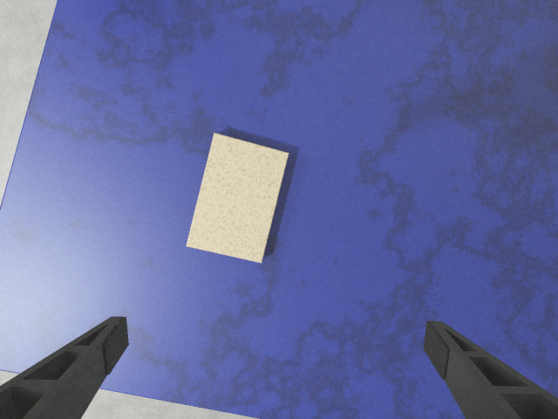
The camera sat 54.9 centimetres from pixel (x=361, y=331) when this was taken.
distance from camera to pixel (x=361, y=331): 54.9 centimetres
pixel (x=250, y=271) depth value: 52.2 centimetres
